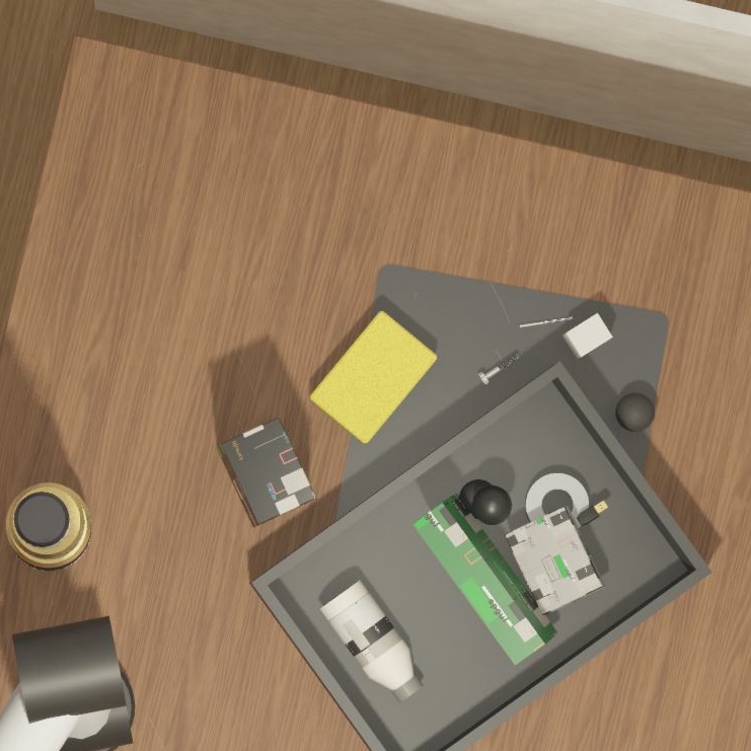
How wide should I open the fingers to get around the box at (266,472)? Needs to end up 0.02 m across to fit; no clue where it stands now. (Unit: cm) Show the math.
Distance from the camera ≈ 490.3 cm
Edge pixels: (234, 487), (297, 457)
Apparent size = √((297 − 234)² + (487 − 457)²) = 70 px
Focal length ≈ 4990 px
Actual size = distance from the camera × apparent size ÷ focal length = 490.3 × 70 ÷ 4990 = 6.9 cm
